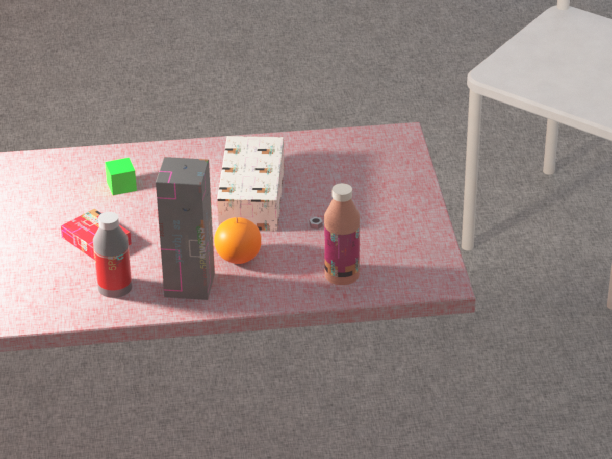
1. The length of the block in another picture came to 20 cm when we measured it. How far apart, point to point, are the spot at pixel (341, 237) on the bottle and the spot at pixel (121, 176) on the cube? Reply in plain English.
Straight-line distance, the spot at pixel (341, 237) on the bottle to the spot at pixel (121, 176) on the cube: 45 cm.
